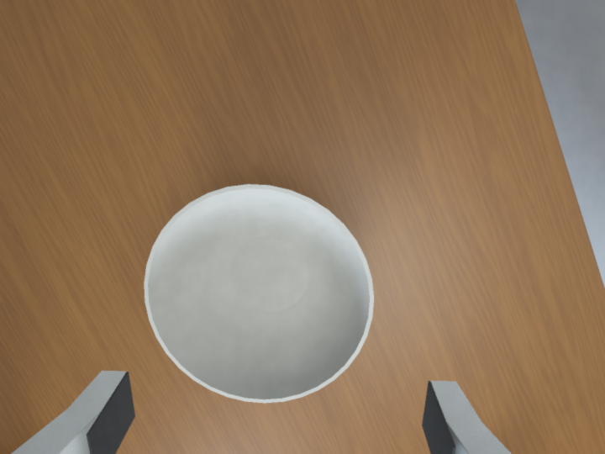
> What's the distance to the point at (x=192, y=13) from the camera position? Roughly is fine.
About 33 cm
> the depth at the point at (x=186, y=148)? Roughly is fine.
About 35 cm
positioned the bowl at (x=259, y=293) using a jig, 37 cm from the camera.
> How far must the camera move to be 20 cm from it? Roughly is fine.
17 cm
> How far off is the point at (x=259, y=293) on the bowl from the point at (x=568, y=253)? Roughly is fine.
About 26 cm
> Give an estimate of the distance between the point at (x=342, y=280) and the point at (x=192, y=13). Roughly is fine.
About 24 cm
